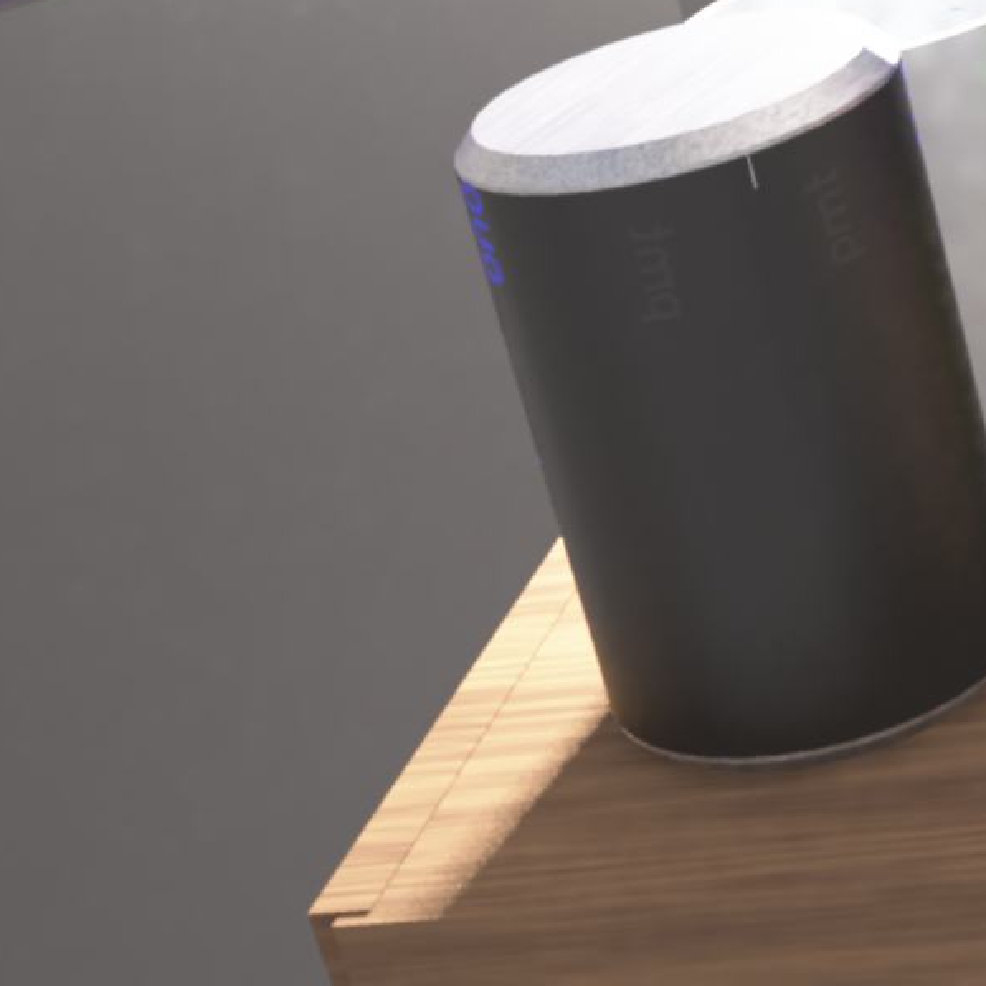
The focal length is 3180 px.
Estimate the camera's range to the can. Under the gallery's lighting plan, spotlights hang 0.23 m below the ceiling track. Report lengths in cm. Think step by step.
True size ≈ 7.2 cm
Edges: (535, 448), (964, 341)
Size in the image = sqrt((964 - 535)^2 + (448 - 341)^2) = 442 px
Depth = focal length * true size / size in the image = 3180 * 7.2 / 442 = 51.8 cm
